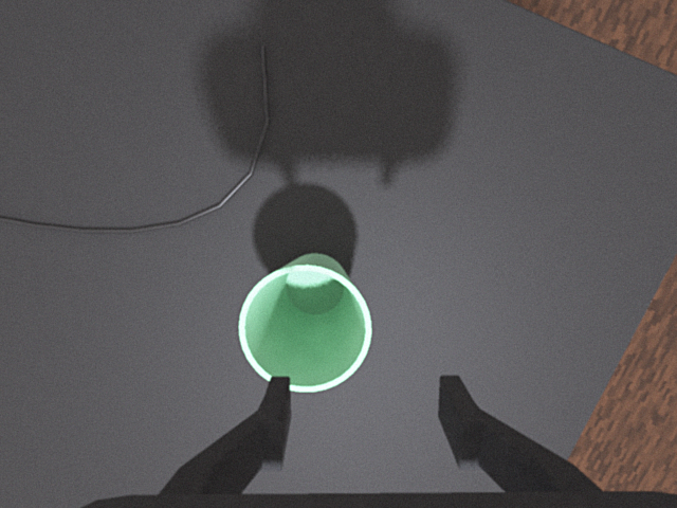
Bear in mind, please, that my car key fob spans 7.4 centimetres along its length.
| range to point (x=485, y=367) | 36.8 centimetres. |
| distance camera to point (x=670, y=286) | 112.4 centimetres. |
